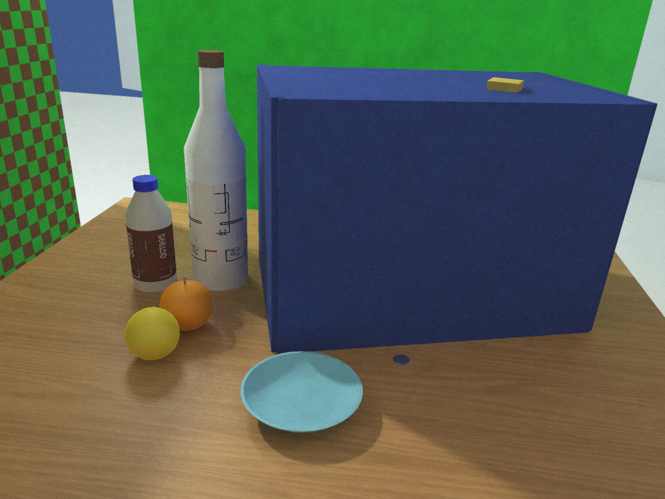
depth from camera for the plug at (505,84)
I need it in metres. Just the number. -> 0.598
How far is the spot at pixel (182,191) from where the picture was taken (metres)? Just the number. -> 1.171
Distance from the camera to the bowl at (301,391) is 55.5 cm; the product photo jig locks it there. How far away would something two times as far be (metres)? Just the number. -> 1.11
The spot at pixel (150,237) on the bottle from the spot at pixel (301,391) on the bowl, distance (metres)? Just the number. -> 0.291
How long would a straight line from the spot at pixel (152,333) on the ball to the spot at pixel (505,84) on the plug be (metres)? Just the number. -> 0.459
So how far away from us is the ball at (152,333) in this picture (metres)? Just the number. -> 0.565
